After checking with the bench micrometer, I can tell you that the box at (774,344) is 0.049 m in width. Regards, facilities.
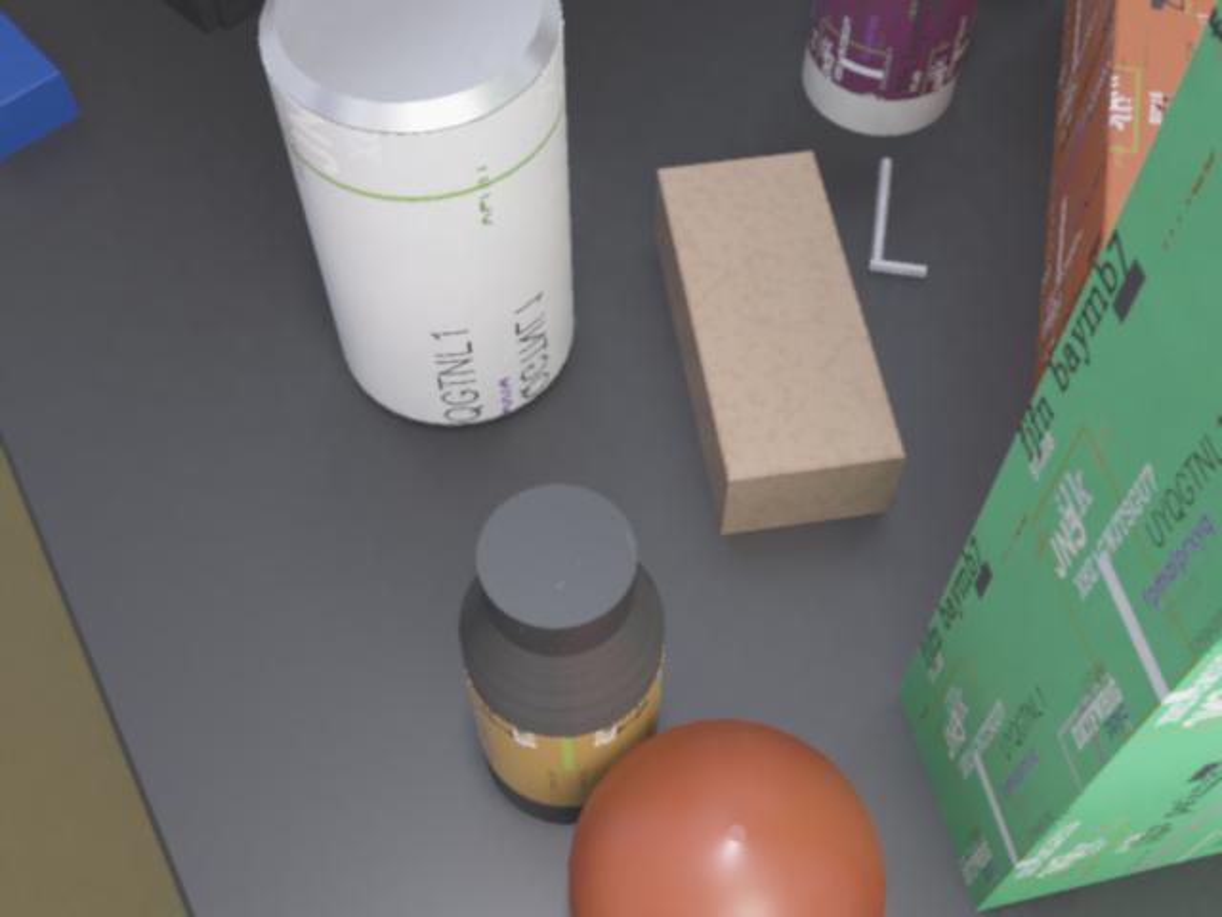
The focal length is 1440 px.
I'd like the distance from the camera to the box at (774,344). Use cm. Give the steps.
True span: about 4.9 cm (your figure)
Edges: (684, 360), (861, 320)
Span in the image = sqrt((861 - 684)^2 + (360 - 320)^2) = 181 px
Distance from the camera = focal length * true span / span in the image = 1440 * 4.9 / 181 = 39.0 cm
